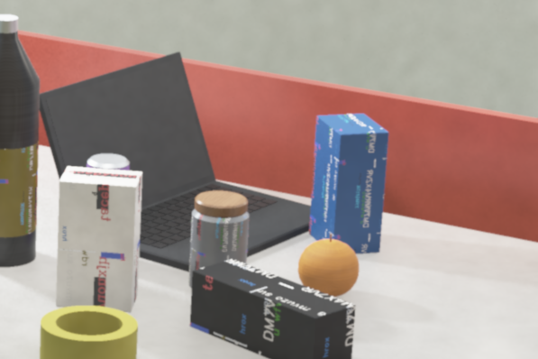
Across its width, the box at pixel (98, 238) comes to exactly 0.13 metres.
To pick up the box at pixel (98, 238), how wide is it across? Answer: 0.13 metres
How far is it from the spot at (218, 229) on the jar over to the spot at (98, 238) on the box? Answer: roughly 0.2 metres
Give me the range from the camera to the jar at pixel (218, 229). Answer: roughly 3.76 metres
